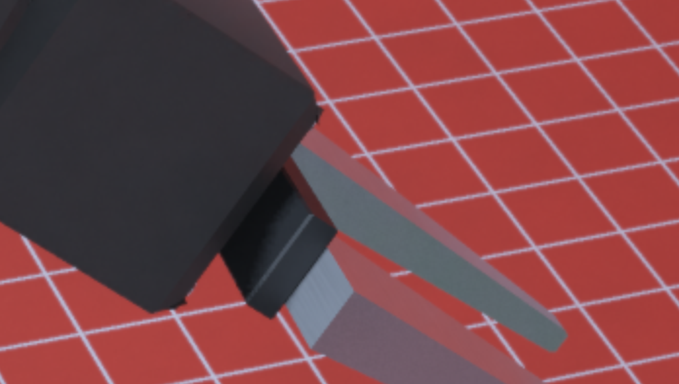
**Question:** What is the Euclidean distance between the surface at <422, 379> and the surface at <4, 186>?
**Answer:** 2.9 inches.

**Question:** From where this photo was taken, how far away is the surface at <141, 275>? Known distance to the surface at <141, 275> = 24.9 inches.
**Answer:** 24.9 inches.

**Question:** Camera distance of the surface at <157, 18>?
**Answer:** 24.3 inches.

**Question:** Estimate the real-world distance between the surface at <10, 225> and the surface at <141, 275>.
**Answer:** 0.9 inches.

